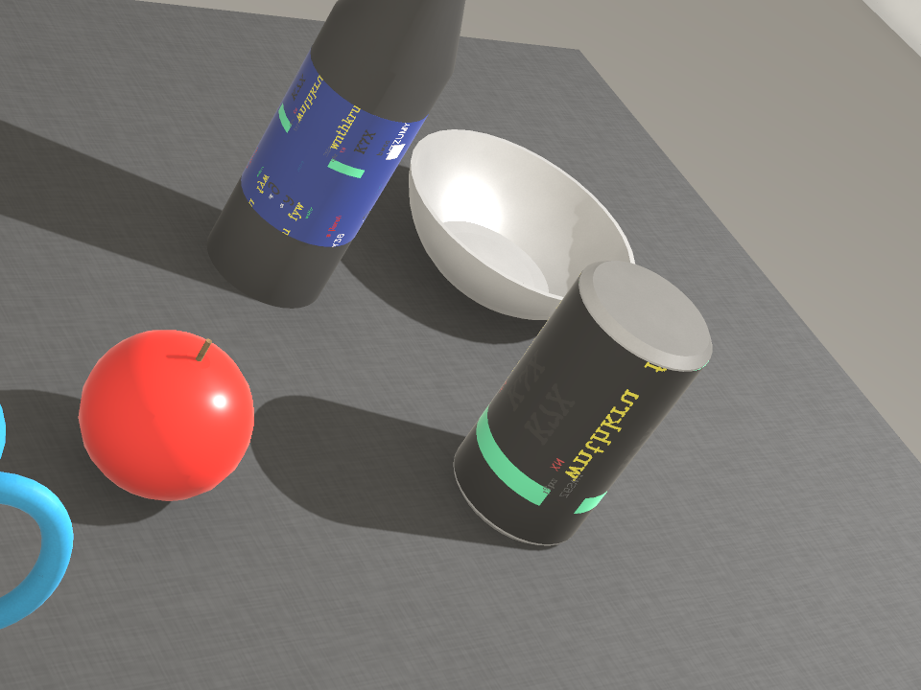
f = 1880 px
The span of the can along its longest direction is 0.13 meters.
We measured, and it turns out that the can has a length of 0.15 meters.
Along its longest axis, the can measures 0.15 meters.
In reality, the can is 0.07 meters wide.
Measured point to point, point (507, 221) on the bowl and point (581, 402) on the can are 0.28 meters apart.
